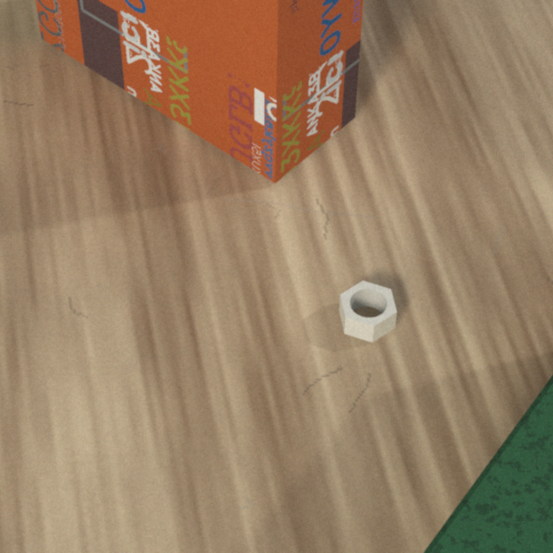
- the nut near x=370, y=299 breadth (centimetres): 1.1
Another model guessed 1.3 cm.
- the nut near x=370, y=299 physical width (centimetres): 1.1
